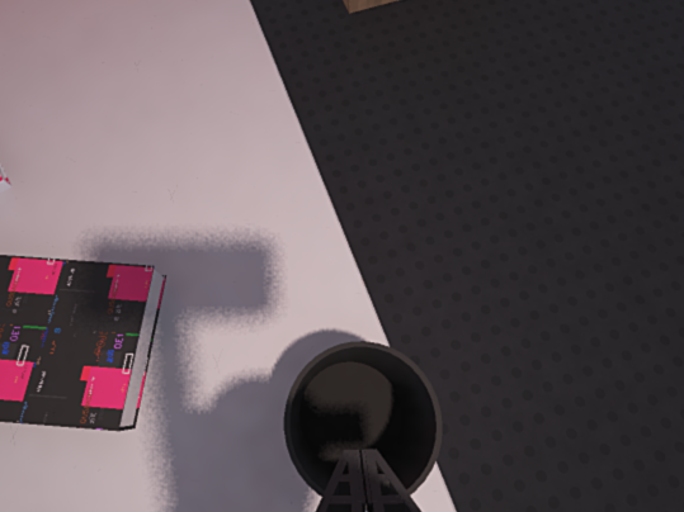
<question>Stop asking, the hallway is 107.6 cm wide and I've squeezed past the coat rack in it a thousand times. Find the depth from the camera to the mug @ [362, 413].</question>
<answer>29.8 cm.</answer>
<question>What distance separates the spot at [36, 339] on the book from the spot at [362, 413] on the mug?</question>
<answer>24.4 cm.</answer>
